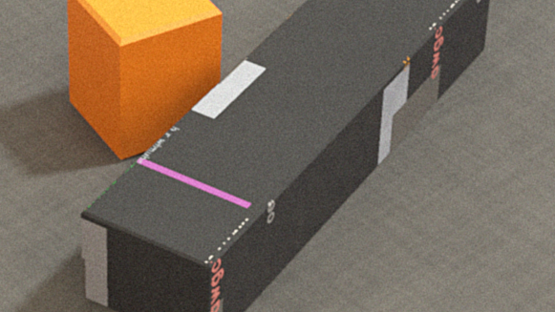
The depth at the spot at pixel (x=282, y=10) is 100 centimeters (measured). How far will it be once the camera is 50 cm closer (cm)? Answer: 50
